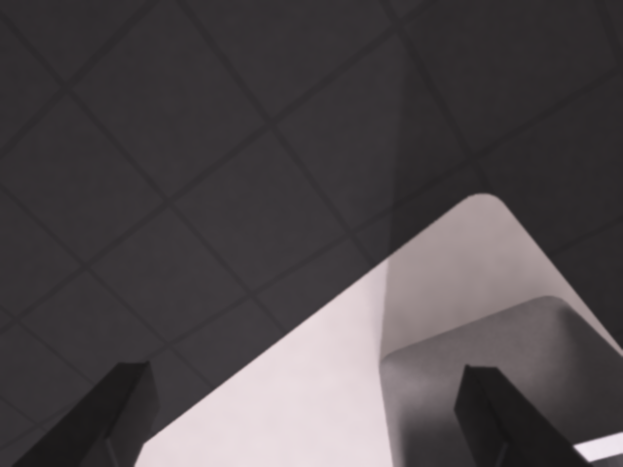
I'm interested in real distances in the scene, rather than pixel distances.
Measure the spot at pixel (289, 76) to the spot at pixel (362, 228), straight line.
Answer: roughly 6cm
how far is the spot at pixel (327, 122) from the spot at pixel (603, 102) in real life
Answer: roughly 8.9cm
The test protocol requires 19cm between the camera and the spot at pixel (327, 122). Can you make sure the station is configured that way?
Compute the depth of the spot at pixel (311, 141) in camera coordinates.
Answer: roughly 12.7cm
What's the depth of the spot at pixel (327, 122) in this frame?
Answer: roughly 12.5cm
